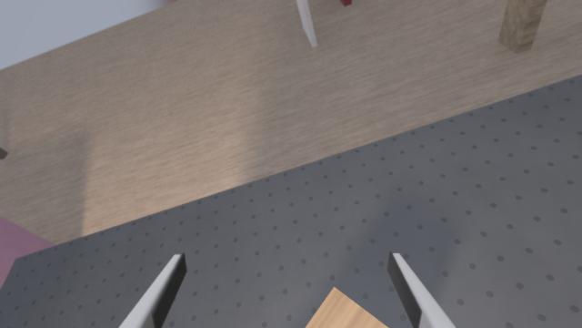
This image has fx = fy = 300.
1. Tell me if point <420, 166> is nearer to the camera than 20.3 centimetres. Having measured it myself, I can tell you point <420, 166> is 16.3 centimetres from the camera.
Yes
